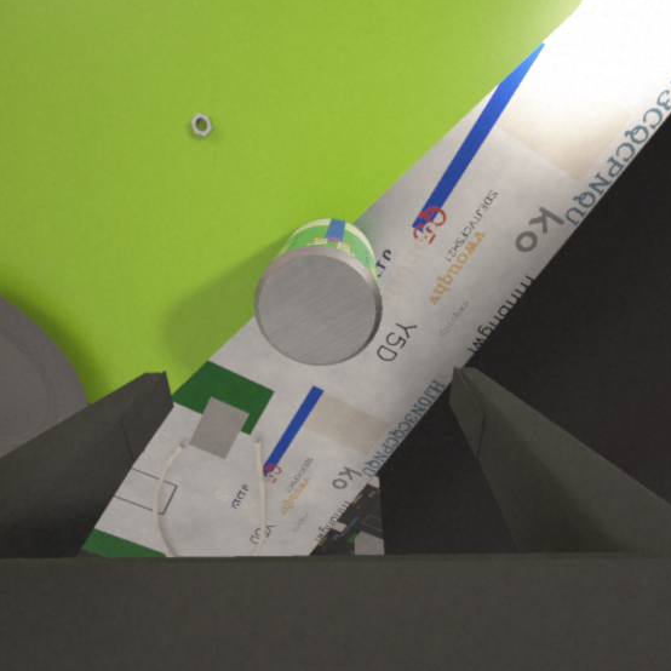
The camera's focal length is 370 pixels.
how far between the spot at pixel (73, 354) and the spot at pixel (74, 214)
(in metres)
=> 0.137
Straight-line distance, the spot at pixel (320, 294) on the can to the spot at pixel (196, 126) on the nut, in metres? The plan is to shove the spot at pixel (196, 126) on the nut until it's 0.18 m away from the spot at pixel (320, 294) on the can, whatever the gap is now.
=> 0.167
